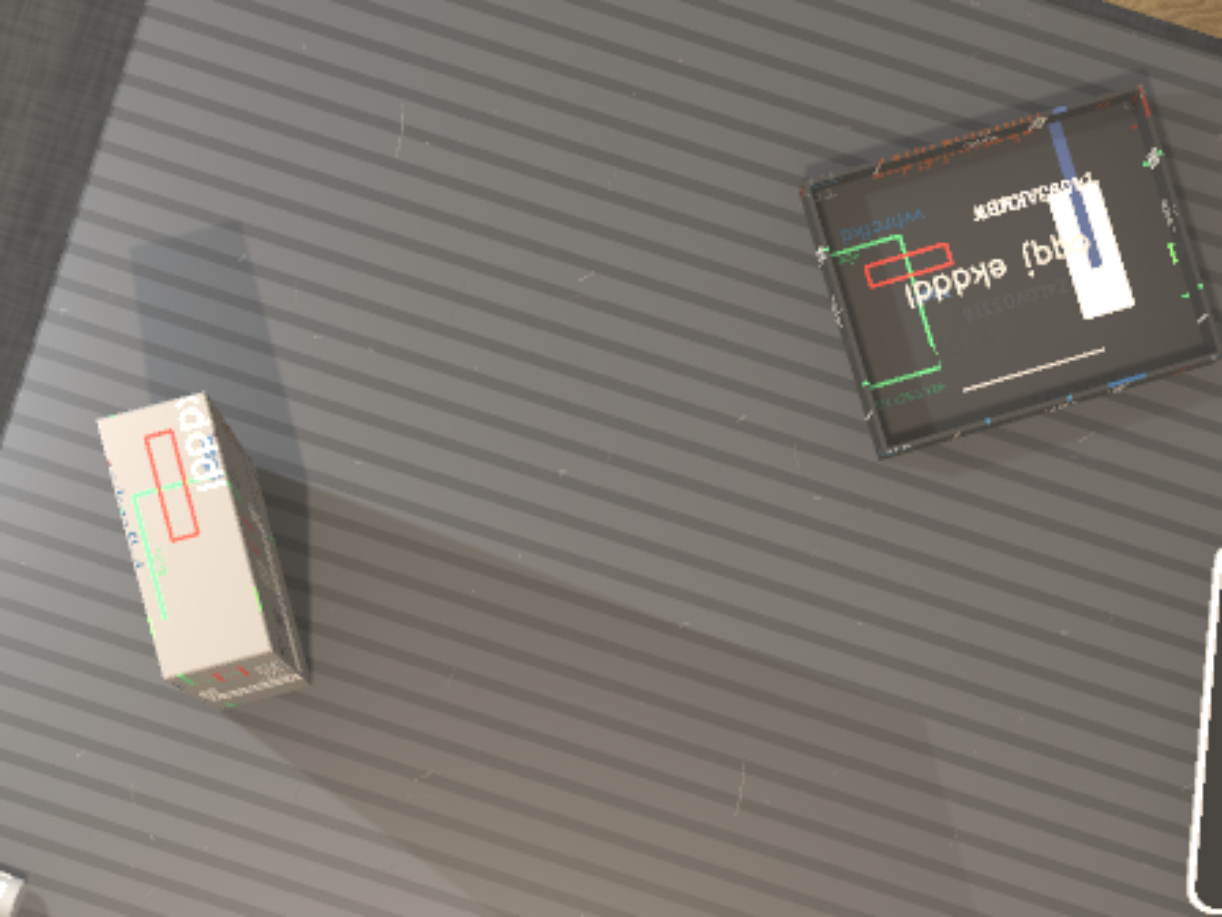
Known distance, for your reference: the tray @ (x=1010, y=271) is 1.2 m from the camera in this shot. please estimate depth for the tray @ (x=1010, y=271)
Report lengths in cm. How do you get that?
Distance = 120.0 cm (your figure)
Answer: 120.0 cm
